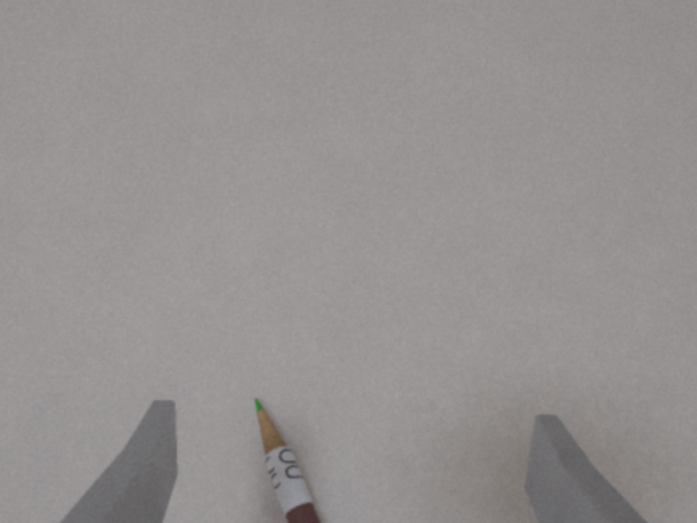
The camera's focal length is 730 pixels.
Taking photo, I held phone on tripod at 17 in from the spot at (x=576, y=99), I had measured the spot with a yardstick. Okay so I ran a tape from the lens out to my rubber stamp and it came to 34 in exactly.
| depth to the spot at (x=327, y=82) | 17 in |
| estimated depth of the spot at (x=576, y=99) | 17 in |
